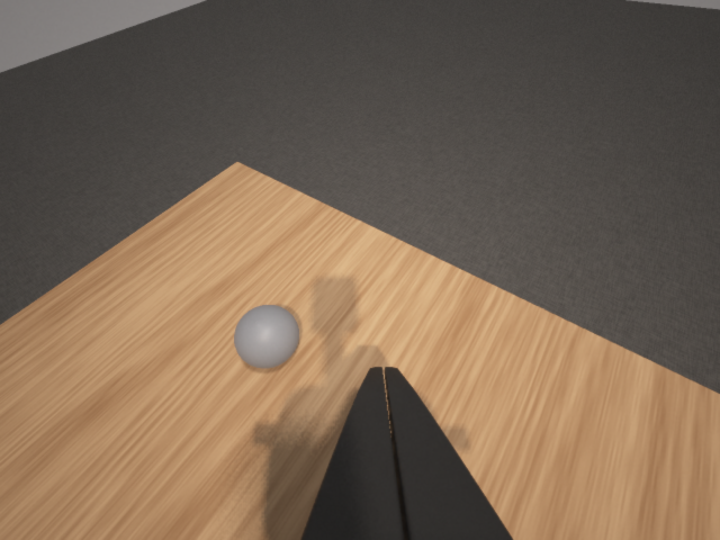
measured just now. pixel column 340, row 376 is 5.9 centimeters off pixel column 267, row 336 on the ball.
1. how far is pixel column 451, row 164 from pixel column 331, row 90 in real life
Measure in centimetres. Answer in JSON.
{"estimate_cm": 112.7}
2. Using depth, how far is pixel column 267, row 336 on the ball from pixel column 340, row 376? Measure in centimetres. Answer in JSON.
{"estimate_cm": 5.9}
